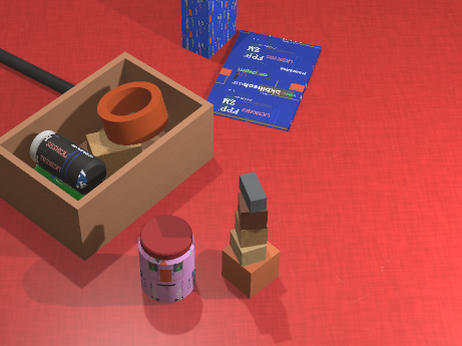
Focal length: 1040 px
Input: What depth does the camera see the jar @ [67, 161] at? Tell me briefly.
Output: About 1.58 m from the camera.
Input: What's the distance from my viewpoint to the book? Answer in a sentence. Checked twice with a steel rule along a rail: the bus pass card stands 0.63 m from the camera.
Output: It's 1.88 m away.
